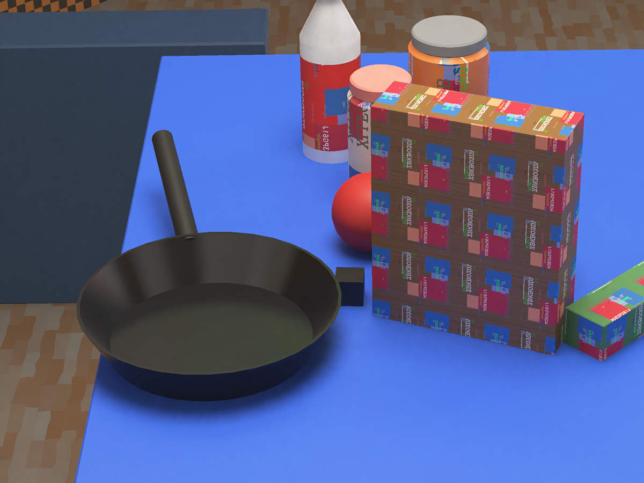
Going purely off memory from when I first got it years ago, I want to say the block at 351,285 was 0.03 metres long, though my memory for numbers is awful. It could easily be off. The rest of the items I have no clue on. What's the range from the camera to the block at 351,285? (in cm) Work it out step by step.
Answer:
Physical size: about 3.7 cm
Edges: (350, 267), (350, 306)
Apparent size = 306 - 267 = 39 px
Focal length: about 1840 px
Depth = focal length * physical size / apparent size = 1840 * 3.7 / 39 = 174.6 cm
